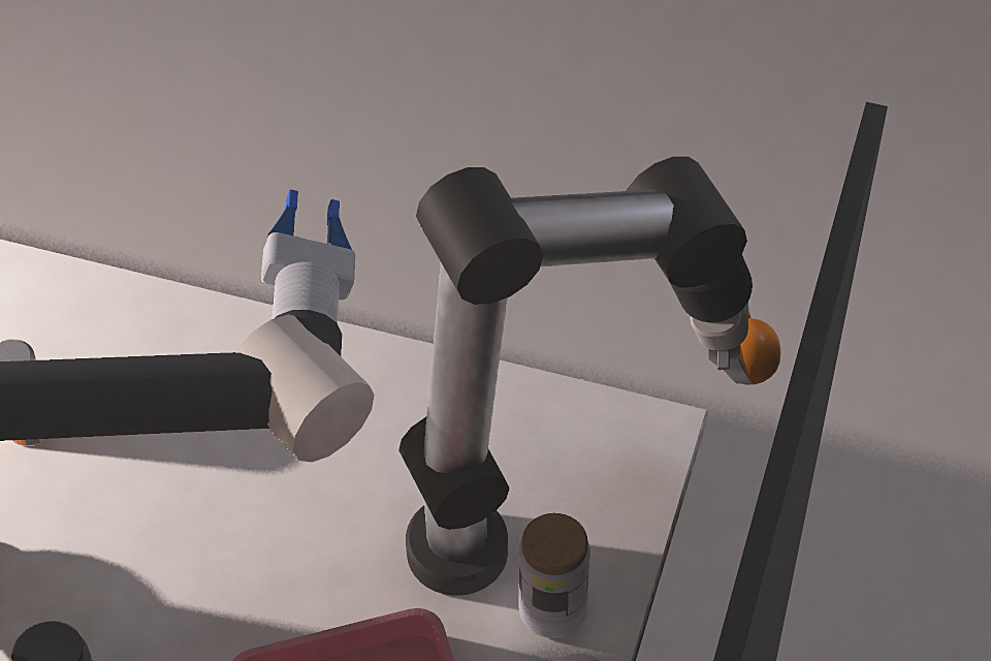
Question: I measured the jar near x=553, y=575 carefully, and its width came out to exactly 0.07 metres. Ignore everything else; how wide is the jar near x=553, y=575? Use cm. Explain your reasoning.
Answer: Real span = 7.0 cm (your figure)
So the width is 7.0 cm.
